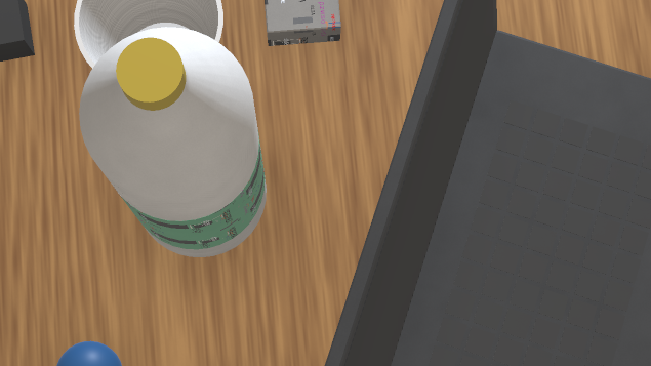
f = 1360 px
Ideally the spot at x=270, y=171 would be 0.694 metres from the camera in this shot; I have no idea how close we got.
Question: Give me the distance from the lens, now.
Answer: About 0.915 metres.

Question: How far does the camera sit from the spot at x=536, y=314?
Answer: About 0.889 metres.

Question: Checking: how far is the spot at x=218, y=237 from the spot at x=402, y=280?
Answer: About 0.117 metres.

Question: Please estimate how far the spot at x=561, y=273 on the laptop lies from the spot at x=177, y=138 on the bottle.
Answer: About 0.344 metres.

